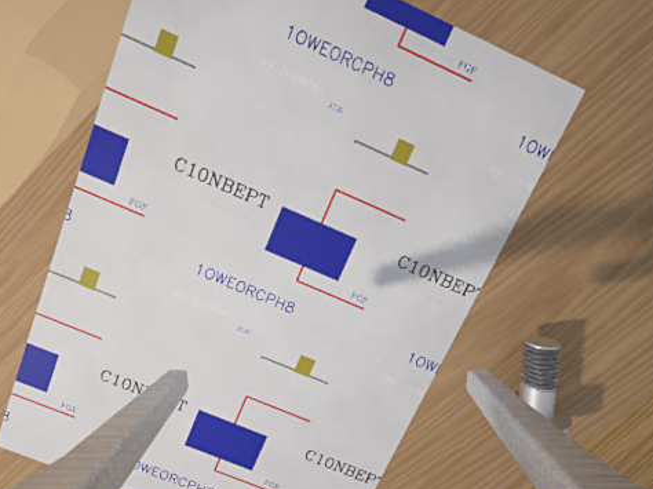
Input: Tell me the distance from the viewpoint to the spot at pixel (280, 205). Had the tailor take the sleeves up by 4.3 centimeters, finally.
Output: Close to 17.4 centimeters.
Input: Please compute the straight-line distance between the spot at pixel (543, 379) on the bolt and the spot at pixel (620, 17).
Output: I get 17.2 centimeters.
